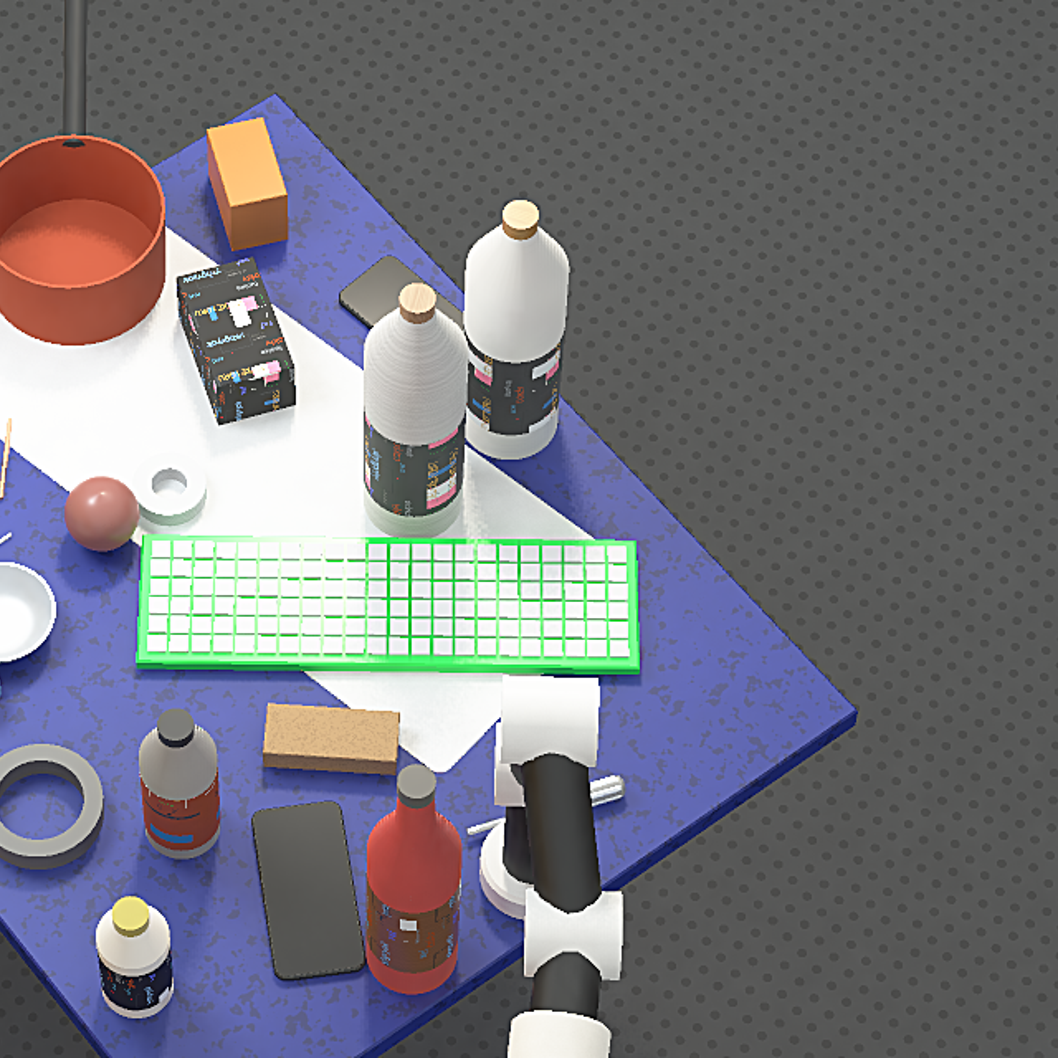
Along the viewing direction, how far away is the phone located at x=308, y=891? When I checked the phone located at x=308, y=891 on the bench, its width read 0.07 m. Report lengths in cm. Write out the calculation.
True size = 7.0 cm (from the question)
Edges: (264, 897), (352, 884)
Apparent size = sqrt((352 - 264)**2 + (897 - 884)**2) = 89 px
Focal length ~ 4190 px
Distance from the camera = focal length * true size / apparent size = 4190 * 7.0 / 89 = 329.6 cm
